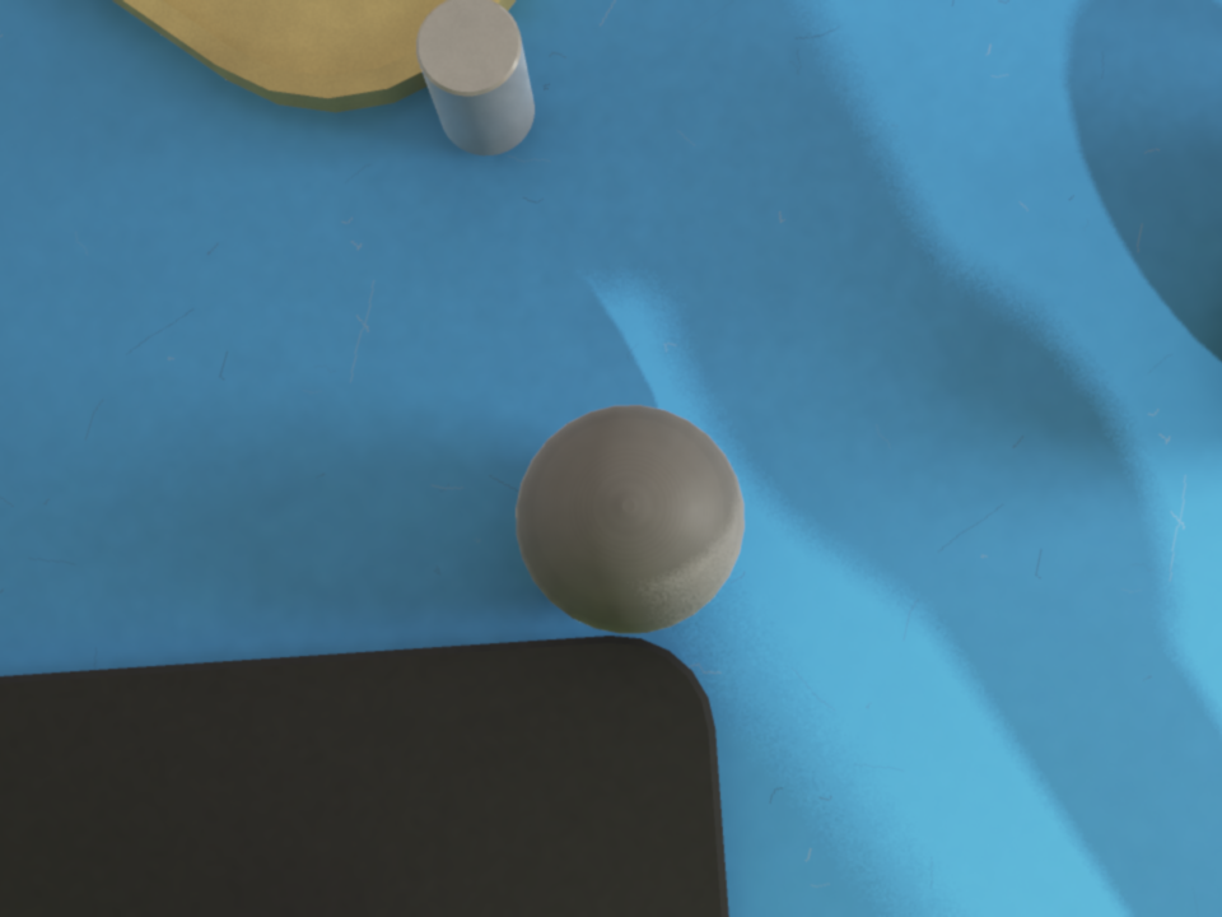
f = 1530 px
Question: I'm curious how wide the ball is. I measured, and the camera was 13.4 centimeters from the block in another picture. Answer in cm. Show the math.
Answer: Distance: about 36.6 cm
Edges: (539, 451), (720, 586)
Size in the image = sqrt((720 - 539)^2 + (586 - 451)^2) = 226 px
True size = distance * size in the image / focal length = 36.6 * 226 / 1530 = 5.4 cm
